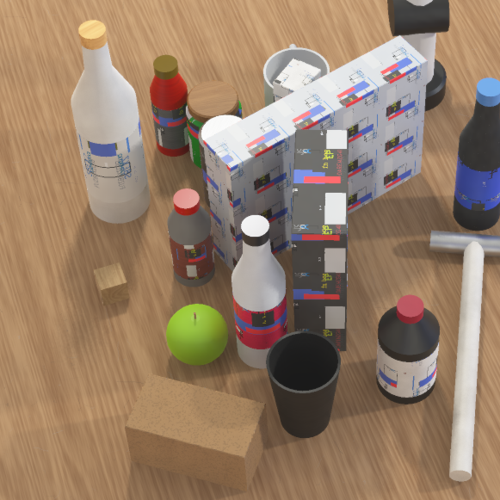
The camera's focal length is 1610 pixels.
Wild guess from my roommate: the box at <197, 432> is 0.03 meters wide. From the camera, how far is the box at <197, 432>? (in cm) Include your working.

True size ≈ 9.9 cm
Edges: (185, 474), (207, 388)
Apparent size = sqrt((207 - 185)^2 + (474 - 388)^2) = 89 px
Distance from the camera = focal length * true size / apparent size = 1610 * 9.9 / 89 = 179.1 cm
